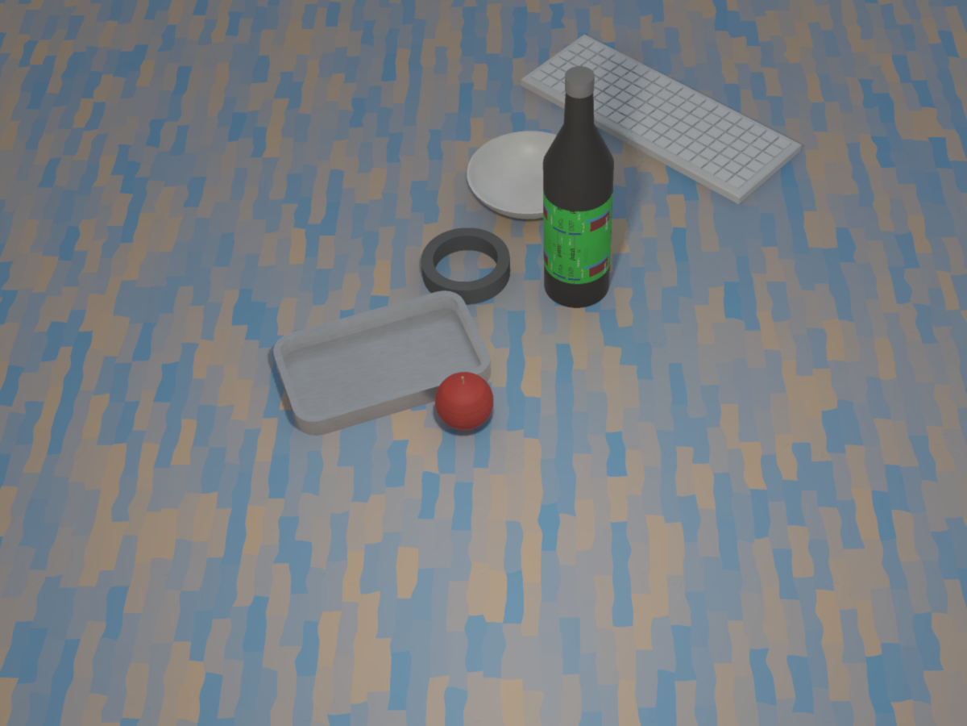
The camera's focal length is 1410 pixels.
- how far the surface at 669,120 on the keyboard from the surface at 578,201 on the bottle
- 0.37 m
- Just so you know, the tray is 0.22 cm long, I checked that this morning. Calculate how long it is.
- That 0.22 cm doesn't fit this picture. I'd estimate 0.22 m.
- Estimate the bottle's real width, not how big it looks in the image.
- 0.07 m
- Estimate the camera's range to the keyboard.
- 1.81 m
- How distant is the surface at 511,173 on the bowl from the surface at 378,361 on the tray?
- 0.34 m
